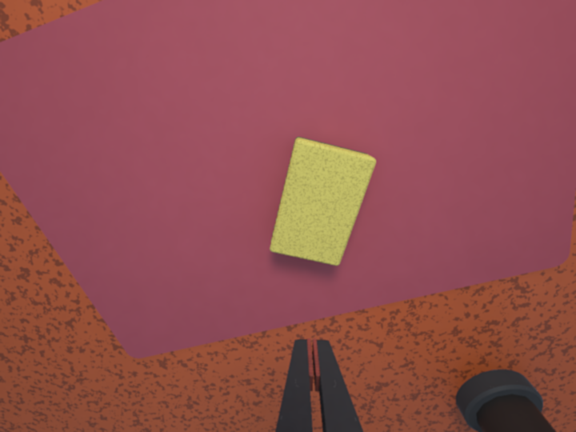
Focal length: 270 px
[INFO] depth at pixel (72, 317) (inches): 12.2
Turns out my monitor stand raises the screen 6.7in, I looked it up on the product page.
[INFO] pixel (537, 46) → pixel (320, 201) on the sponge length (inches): 7.7
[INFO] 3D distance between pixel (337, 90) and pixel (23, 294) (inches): 15.3
